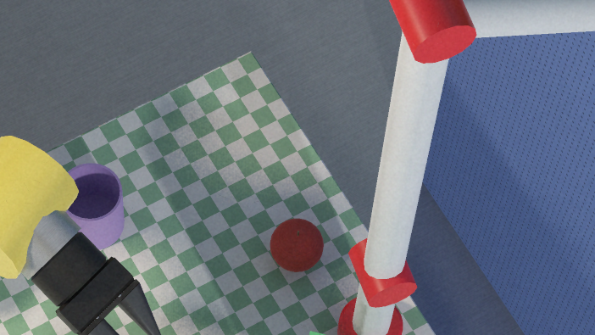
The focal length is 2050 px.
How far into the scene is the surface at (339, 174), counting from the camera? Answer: 3.37 meters
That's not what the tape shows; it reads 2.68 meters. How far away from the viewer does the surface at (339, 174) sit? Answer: 2.68 meters
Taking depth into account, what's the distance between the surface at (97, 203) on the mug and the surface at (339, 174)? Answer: 0.69 meters
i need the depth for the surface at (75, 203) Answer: 2.03 meters
